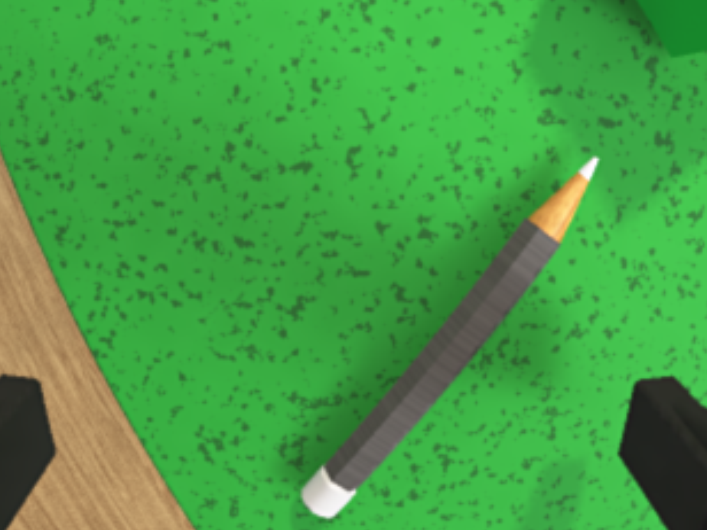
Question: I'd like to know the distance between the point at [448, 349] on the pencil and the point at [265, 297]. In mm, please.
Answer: 39 millimeters.

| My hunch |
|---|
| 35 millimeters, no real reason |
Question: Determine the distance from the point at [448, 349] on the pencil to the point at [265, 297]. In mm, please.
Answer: 39 millimeters.

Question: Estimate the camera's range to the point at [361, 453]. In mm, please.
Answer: 124 millimeters.

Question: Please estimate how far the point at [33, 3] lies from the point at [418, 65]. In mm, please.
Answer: 85 millimeters.

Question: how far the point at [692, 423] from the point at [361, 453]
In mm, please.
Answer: 65 millimeters.

